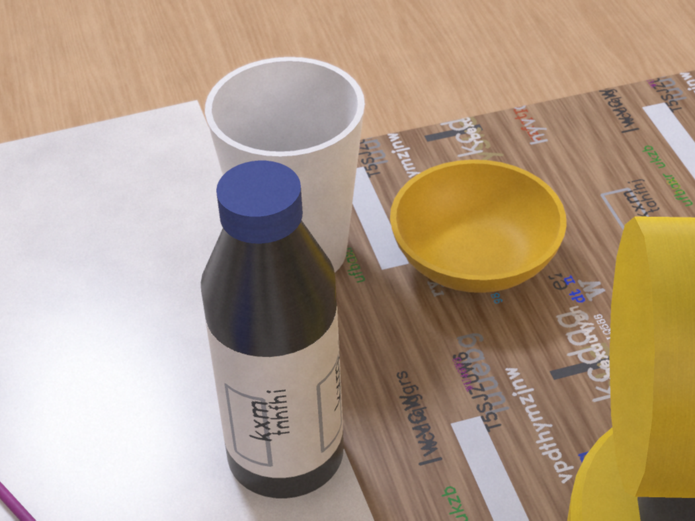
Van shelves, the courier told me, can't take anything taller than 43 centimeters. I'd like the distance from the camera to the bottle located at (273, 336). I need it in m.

Approx. 0.482 meters

